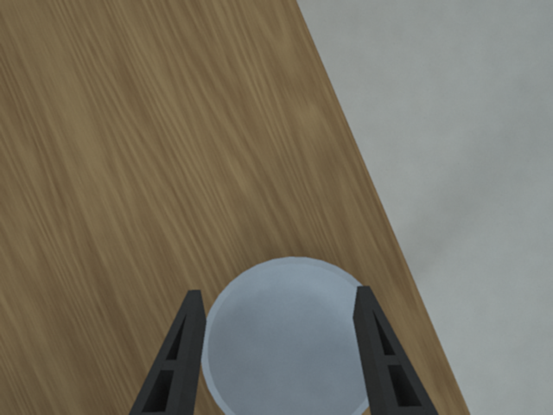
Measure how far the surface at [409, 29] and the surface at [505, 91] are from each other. ~306 mm
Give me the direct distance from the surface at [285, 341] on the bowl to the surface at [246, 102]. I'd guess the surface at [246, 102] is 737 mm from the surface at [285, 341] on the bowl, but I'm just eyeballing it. ~115 mm
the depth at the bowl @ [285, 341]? ~192 mm
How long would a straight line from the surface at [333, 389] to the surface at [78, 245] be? ~138 mm
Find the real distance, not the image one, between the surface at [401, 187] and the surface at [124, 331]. ~986 mm
